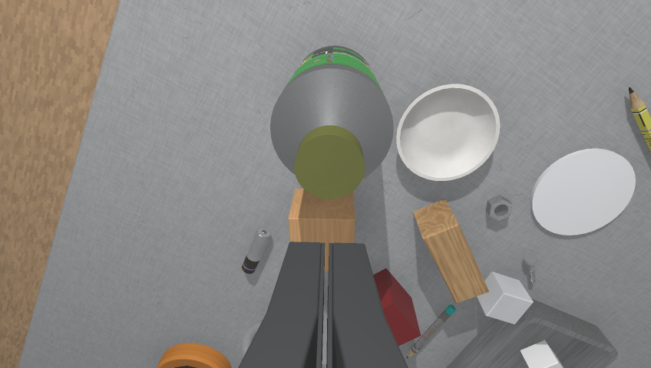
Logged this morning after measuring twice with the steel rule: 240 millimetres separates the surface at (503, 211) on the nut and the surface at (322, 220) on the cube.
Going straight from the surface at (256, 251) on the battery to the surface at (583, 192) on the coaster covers 423 millimetres.
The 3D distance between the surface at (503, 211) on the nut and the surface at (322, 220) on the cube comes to 240 millimetres.
